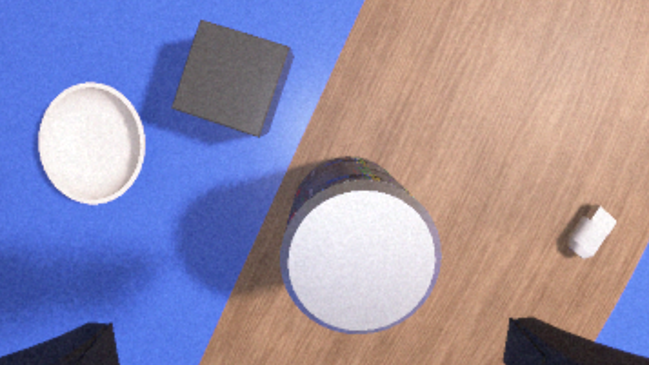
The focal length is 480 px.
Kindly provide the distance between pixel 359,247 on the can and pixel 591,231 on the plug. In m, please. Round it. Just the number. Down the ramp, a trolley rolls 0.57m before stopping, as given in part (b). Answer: 0.2
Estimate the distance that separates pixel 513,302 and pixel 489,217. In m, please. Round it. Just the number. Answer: 0.07
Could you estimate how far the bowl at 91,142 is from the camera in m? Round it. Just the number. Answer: 0.31
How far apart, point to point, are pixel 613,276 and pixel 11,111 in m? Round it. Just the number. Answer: 0.48
